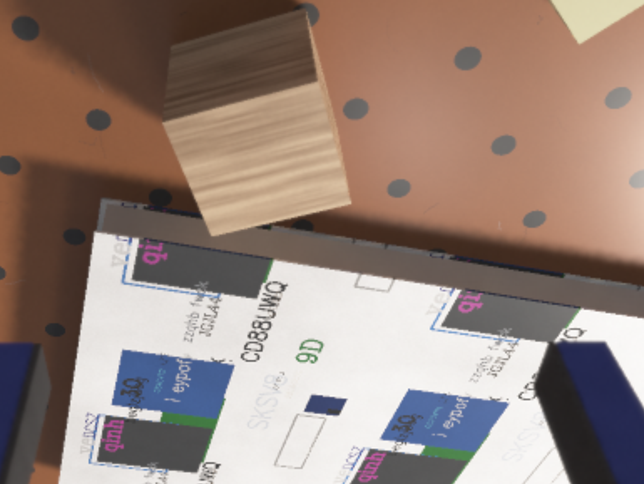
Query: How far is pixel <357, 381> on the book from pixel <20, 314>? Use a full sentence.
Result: Going straight from pixel <357, 381> on the book to pixel <20, 314> covers 0.129 m.
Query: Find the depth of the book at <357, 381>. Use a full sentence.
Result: The camera sees the book at <357, 381> at a depth of 0.3 m.
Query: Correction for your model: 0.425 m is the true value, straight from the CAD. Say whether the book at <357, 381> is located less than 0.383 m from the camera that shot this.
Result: no
